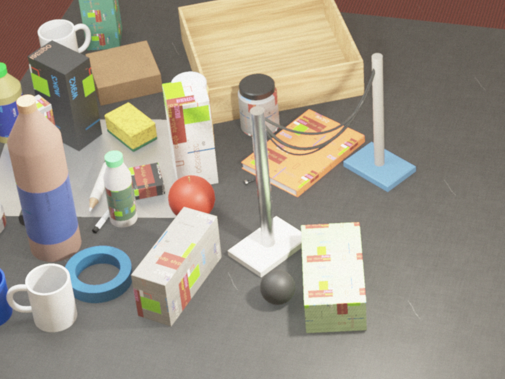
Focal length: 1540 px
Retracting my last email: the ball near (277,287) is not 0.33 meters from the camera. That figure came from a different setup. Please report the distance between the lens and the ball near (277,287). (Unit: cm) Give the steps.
True size ≈ 5.5 cm
Edges: (260, 287), (294, 287)
Size in the image = 294 − 260 = 34 px
Distance from the camera = focal length × true size / size in the image = 1540 × 5.5 / 34 = 249.1 cm
